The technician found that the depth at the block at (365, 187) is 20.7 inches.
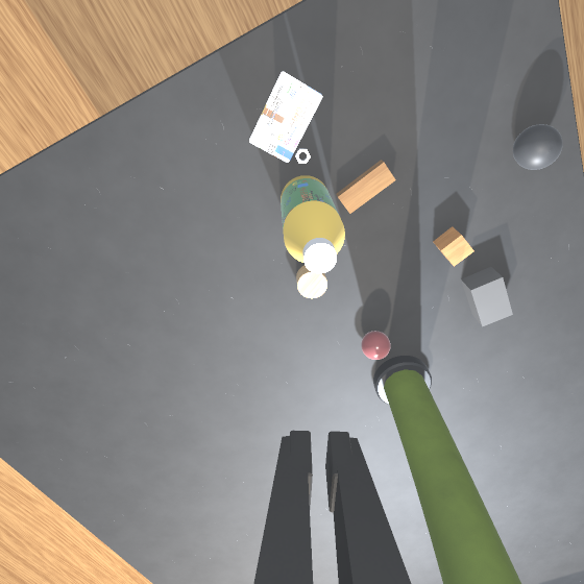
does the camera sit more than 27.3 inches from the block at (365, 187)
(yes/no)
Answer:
no
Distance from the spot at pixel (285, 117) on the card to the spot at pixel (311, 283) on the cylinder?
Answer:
roughly 8.2 inches
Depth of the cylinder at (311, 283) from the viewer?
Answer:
roughly 22.5 inches
